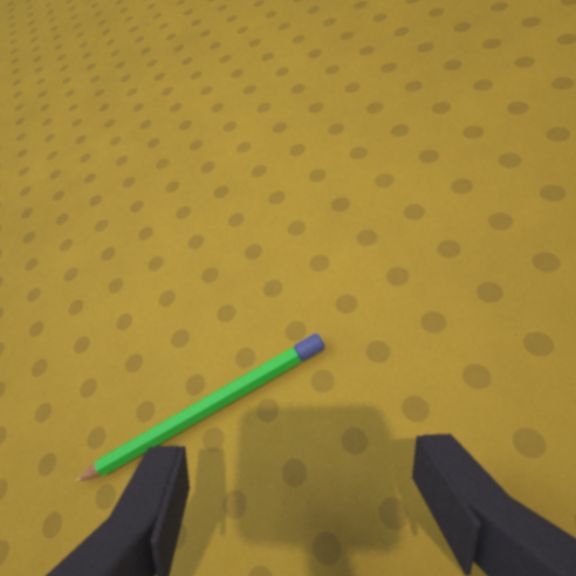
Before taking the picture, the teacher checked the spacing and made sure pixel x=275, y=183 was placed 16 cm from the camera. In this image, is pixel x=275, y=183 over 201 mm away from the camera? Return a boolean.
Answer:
false
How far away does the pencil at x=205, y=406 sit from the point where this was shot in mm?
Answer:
112 mm
